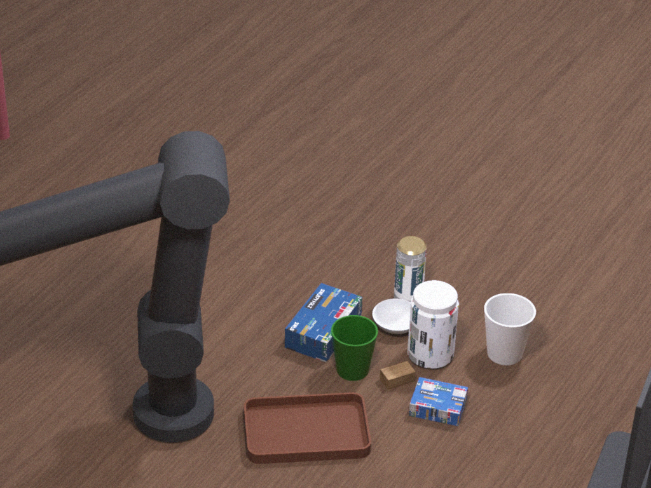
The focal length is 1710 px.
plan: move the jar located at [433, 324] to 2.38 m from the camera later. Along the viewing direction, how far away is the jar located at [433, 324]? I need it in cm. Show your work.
Real span ≈ 15.6 cm
Opposite edges: (430, 368), (436, 280)
Apparent span = sqrt((436 - 430)^2 + (368 - 280)^2) = 88 px
Depth = focal length * real span / apparent span = 1710 * 15.6 / 88 = 303.1 cm
